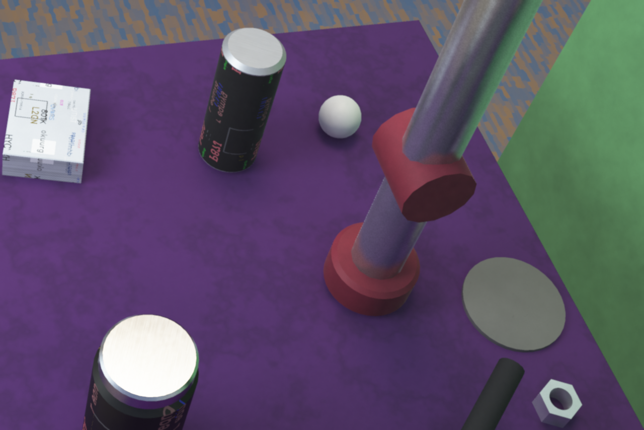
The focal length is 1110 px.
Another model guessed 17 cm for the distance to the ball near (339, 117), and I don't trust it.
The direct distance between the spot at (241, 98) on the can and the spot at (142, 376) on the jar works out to 30 cm.
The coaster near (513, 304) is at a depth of 97 cm.
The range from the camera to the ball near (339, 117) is 101 cm.
